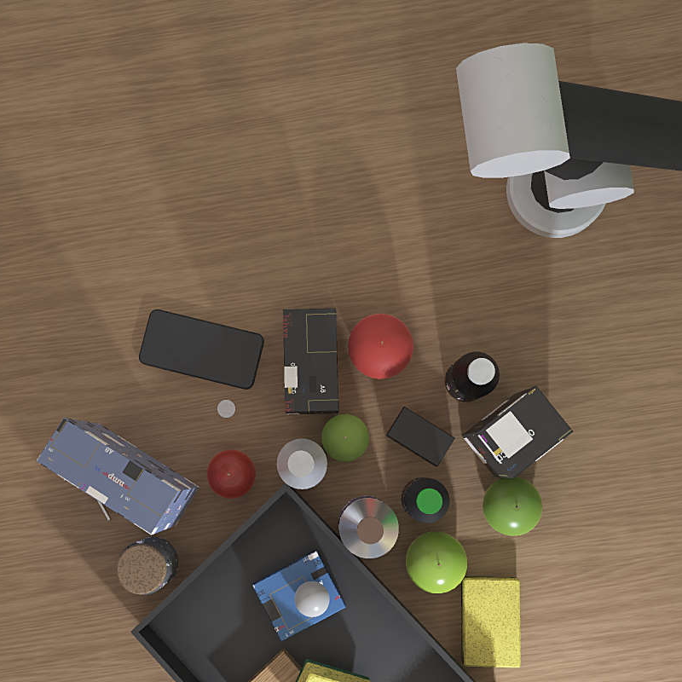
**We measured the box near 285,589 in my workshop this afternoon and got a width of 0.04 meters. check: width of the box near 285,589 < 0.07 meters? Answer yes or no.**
Yes

